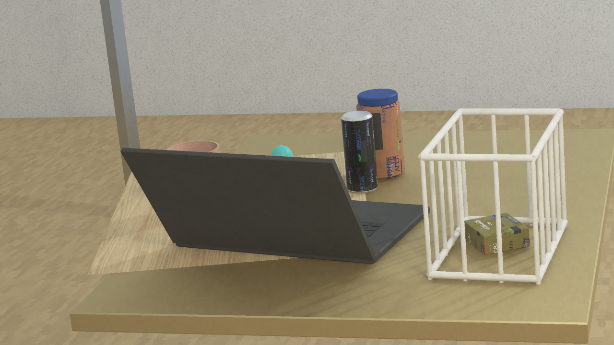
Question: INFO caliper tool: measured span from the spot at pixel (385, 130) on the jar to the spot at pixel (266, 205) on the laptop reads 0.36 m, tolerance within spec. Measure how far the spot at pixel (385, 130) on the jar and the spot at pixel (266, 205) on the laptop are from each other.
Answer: 0.36 m.

